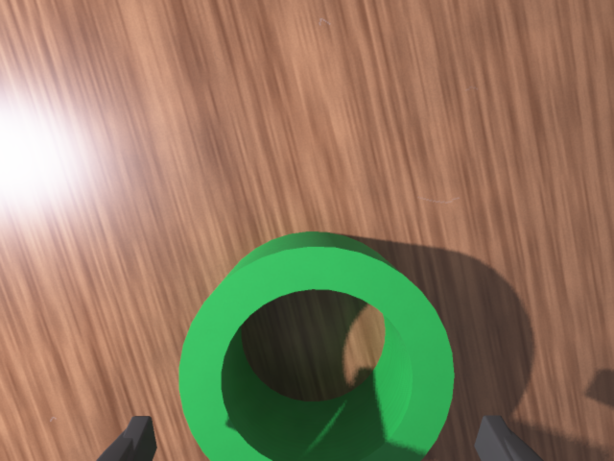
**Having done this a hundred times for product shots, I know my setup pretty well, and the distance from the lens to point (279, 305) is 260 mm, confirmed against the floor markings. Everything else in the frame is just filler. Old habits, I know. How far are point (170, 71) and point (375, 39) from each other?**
137 mm.

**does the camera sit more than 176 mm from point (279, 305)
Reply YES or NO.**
YES.

